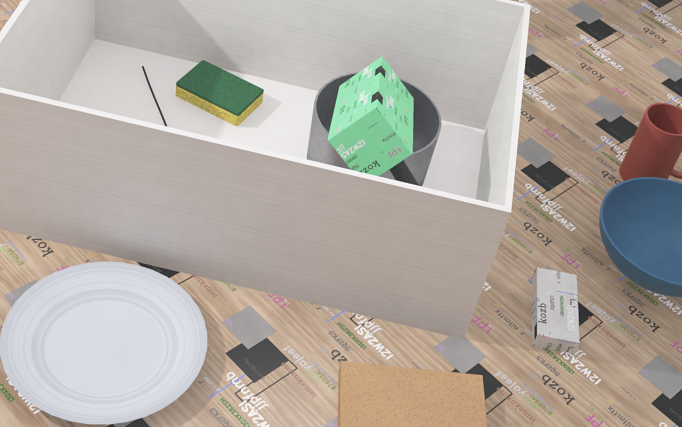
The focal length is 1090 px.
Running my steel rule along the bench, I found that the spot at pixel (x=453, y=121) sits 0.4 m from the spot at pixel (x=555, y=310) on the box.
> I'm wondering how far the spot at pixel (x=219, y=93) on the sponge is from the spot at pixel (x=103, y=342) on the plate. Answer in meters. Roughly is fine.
0.5
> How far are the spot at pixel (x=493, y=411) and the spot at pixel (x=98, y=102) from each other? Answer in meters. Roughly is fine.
0.7
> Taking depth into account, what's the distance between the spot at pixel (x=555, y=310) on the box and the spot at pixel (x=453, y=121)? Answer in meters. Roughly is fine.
0.4
